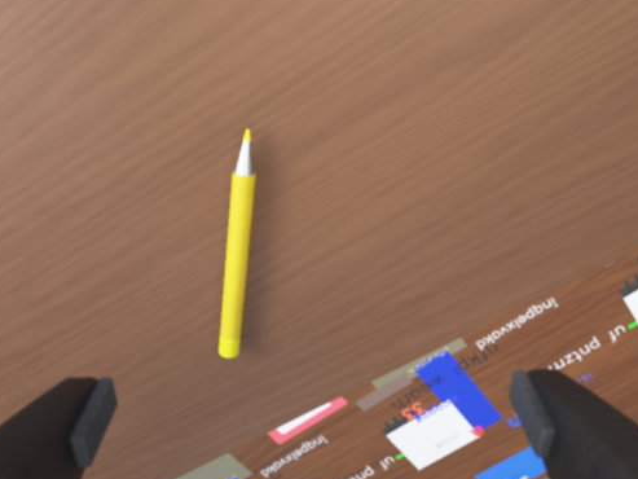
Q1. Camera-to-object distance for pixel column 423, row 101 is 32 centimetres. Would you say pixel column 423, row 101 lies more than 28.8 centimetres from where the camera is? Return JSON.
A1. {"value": true}

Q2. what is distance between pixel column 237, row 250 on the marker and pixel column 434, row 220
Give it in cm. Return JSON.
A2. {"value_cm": 12.6}

